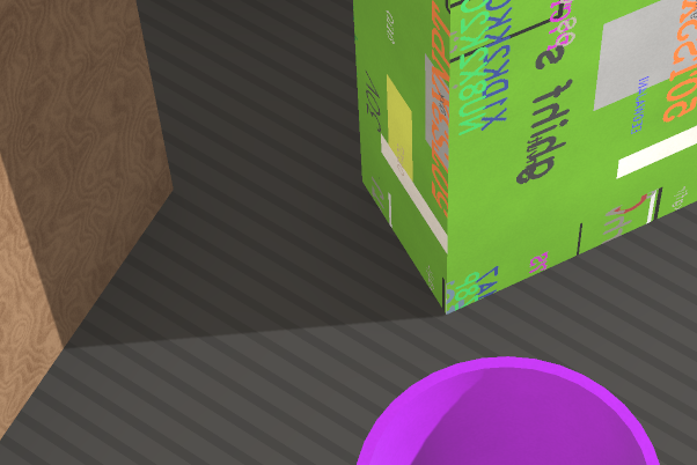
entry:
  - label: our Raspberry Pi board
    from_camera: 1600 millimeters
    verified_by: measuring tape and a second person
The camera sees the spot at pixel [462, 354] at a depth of 584 millimeters.
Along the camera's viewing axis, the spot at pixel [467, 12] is 475 millimeters out.
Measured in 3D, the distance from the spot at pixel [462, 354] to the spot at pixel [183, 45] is 155 millimeters.
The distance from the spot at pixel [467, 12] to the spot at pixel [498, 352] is 143 millimeters.
